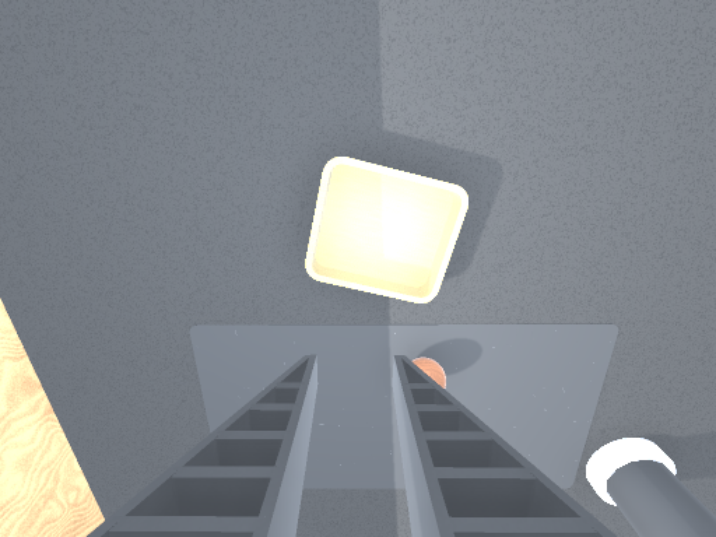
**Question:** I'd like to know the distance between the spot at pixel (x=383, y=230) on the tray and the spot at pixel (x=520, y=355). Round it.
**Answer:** 20 cm

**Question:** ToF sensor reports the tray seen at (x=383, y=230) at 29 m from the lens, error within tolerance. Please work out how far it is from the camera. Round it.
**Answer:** It looks closer to 29 cm, so I'd double-check that 29 m.

